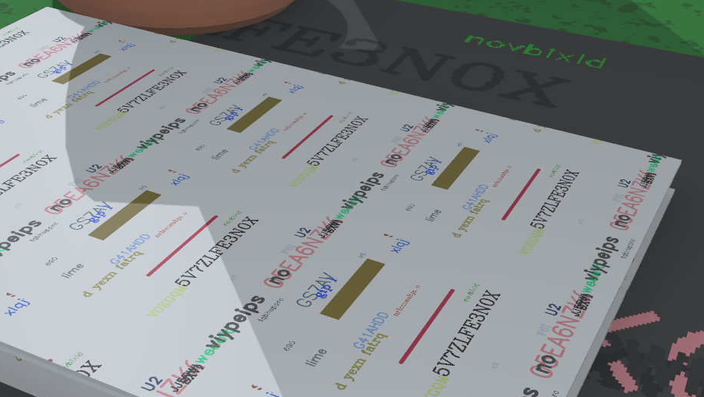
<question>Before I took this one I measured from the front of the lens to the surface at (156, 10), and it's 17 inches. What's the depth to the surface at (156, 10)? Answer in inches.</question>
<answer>17</answer>
